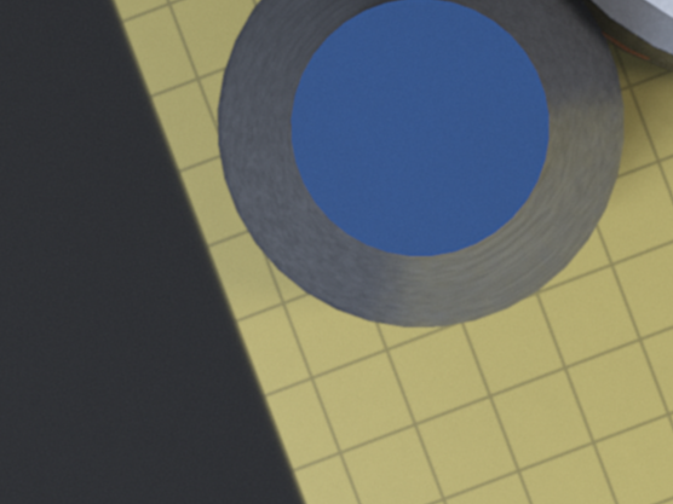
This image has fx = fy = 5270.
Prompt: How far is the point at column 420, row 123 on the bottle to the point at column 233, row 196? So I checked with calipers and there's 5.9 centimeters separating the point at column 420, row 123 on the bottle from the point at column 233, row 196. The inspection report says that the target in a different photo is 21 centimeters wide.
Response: 5.9 centimeters

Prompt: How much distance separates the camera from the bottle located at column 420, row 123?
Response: 73.2 centimeters

